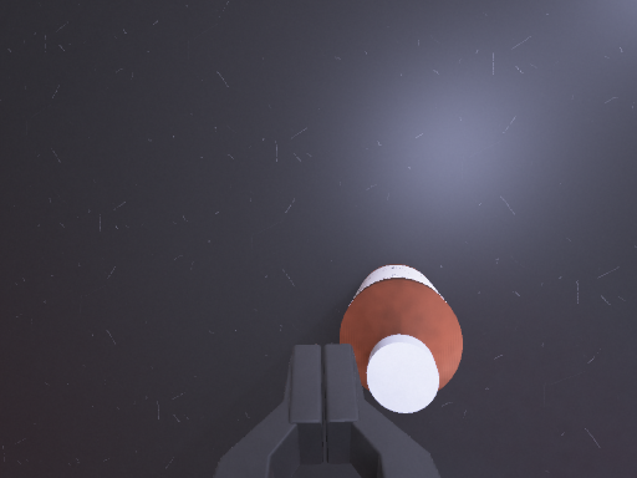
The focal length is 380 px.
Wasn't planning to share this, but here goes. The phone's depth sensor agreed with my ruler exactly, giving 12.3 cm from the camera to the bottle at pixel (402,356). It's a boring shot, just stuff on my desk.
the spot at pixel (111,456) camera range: 30.7 cm
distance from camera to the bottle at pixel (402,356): 12.3 cm
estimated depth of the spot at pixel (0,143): 32.4 cm
